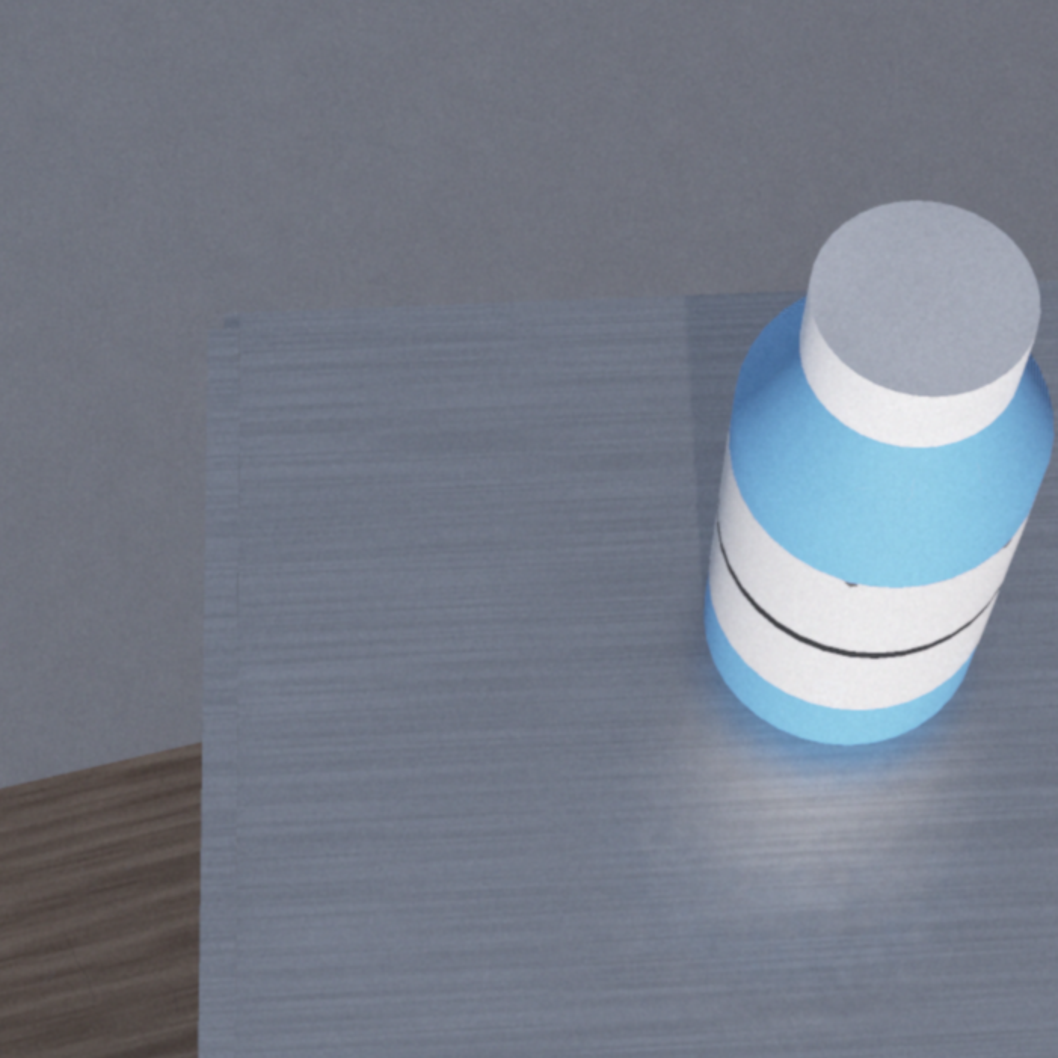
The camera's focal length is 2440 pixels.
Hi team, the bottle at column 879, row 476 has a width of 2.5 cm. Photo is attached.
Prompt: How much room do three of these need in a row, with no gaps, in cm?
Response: 7.5 cm

